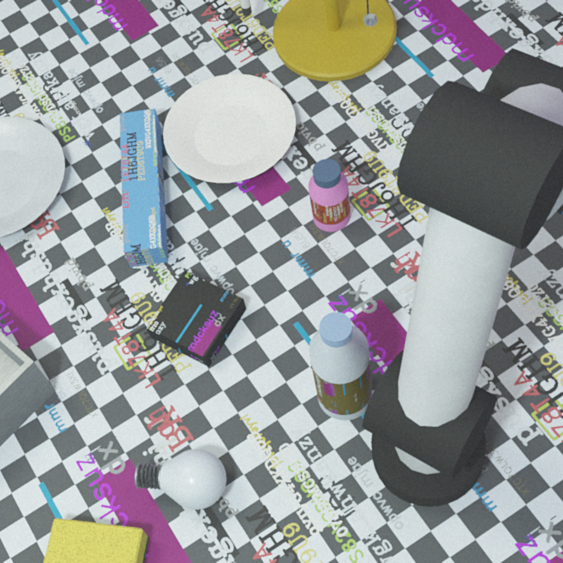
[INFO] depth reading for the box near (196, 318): 114 centimetres
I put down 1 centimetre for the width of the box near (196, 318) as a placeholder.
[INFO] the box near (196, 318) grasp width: 8 centimetres
